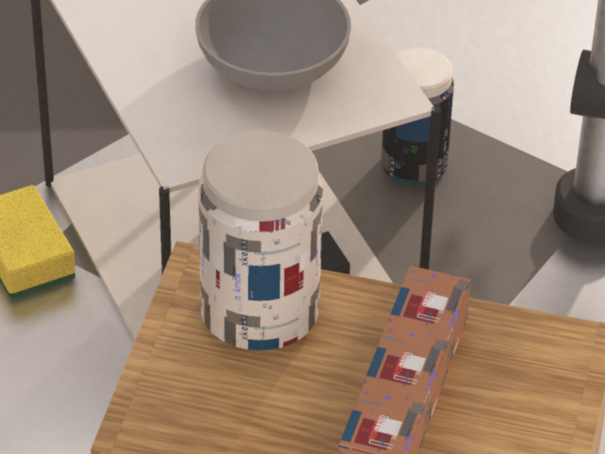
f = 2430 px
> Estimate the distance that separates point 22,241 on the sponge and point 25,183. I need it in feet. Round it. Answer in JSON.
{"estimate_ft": 5}
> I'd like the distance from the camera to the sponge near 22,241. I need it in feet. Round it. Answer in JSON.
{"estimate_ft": 7}
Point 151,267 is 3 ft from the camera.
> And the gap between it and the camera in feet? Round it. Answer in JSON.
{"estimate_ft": 3}
